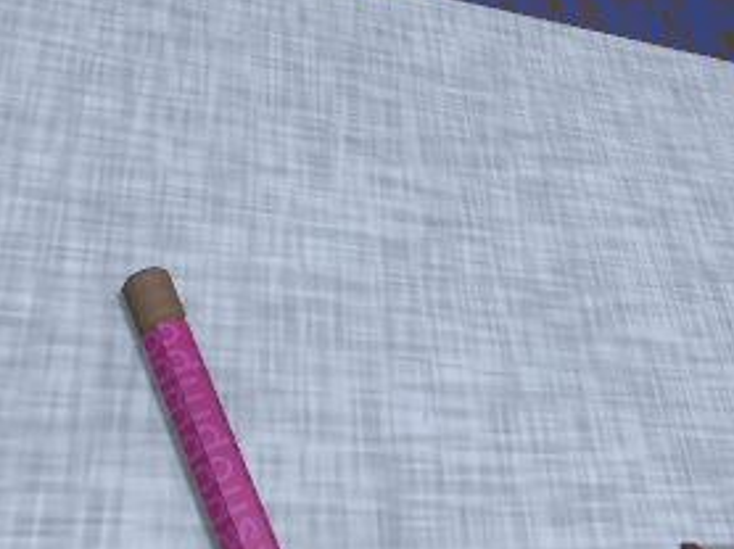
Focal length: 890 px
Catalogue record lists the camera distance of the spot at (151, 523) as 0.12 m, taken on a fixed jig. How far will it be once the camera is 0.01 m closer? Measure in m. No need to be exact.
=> 0.11 m
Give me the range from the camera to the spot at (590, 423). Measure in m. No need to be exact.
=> 0.15 m
